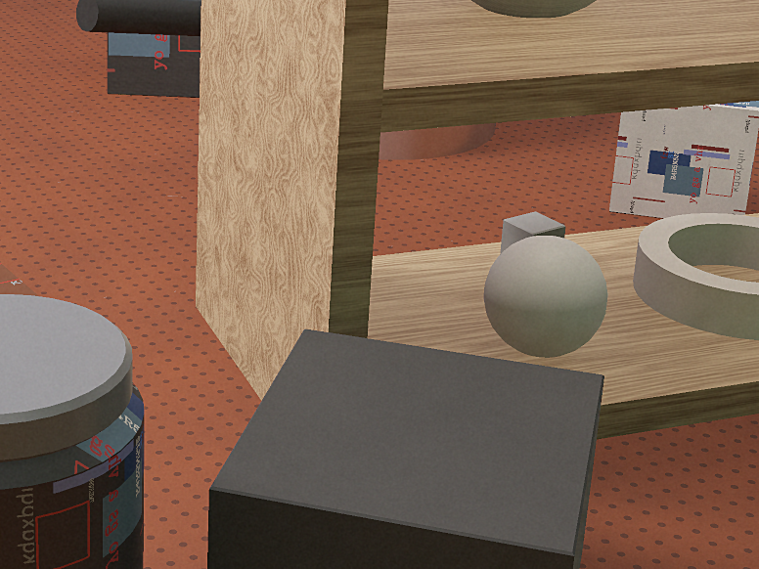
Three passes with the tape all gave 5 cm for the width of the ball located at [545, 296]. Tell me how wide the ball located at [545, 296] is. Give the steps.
Actual span = 5.0 cm (as stated)
There's nothing to calculate: the width is 5.0 cm.
